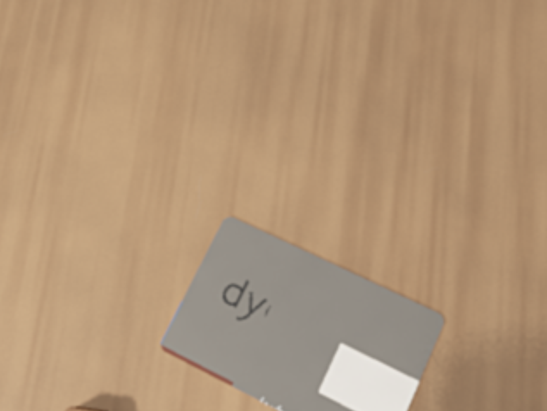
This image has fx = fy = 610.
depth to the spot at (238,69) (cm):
23.9
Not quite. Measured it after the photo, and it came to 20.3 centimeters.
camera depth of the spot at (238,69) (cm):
20.3
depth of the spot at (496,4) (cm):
20.5
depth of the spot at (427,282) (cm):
18.2
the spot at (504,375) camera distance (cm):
17.4
